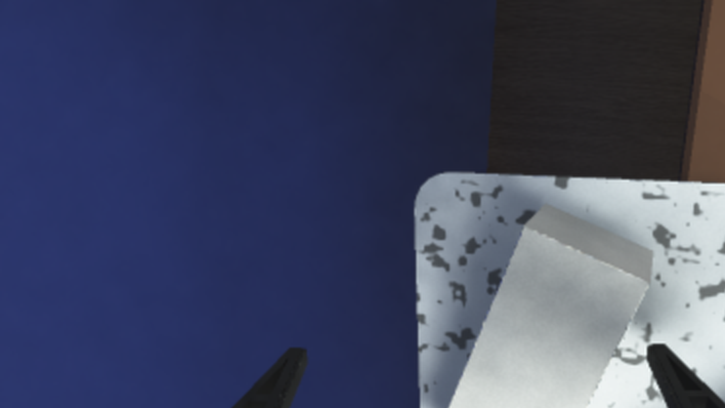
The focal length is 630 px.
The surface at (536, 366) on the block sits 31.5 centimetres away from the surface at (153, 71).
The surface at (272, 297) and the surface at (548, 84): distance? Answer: ~67.3 centimetres
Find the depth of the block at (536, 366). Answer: ~16.5 centimetres
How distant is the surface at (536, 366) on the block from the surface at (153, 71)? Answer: 31.5 centimetres
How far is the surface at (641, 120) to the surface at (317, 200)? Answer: ~62.9 centimetres
